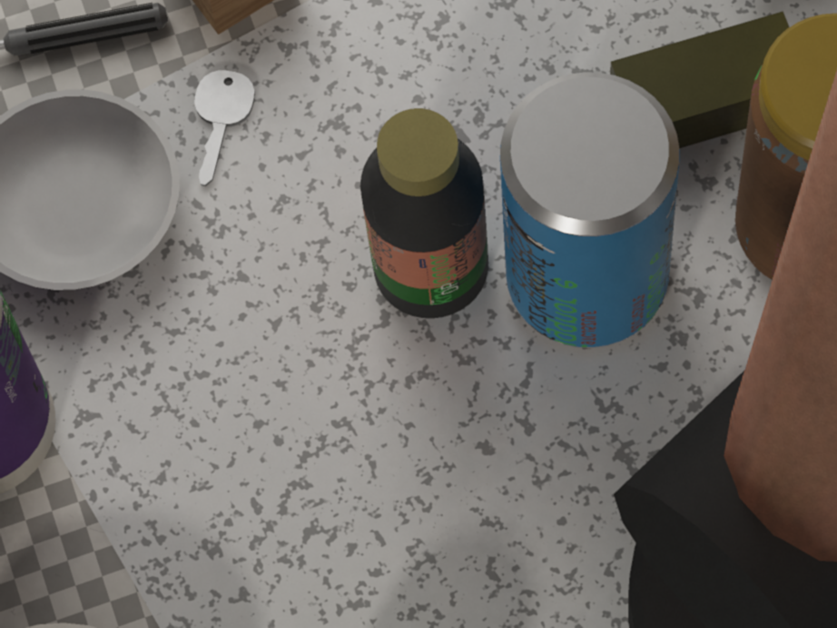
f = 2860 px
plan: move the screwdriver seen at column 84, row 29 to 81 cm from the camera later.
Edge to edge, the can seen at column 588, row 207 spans 6 cm.
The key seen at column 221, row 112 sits 118 cm from the camera.
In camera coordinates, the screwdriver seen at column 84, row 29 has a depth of 119 cm.
